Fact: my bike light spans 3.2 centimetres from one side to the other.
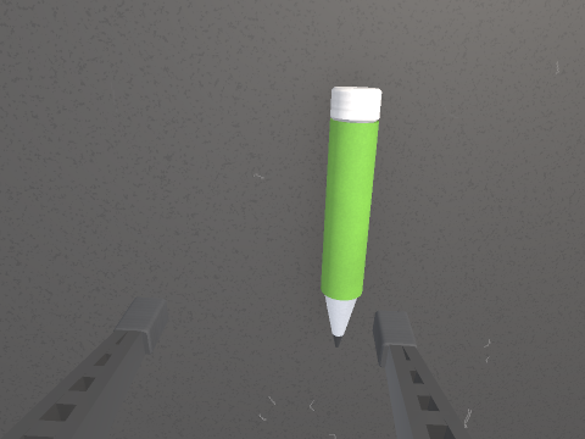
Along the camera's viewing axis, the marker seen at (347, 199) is 15 centimetres out.
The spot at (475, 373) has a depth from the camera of 21 centimetres.
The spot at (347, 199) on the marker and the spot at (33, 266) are 12 centimetres apart.
